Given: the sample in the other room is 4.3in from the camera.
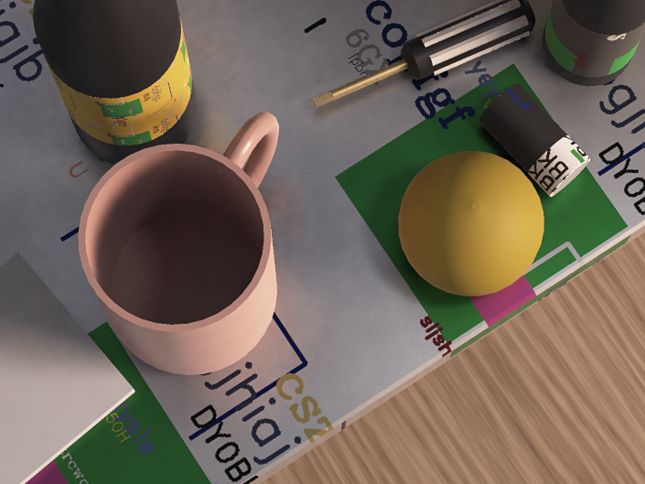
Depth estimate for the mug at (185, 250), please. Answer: About 39.4in
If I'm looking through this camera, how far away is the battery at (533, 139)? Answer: About 39in
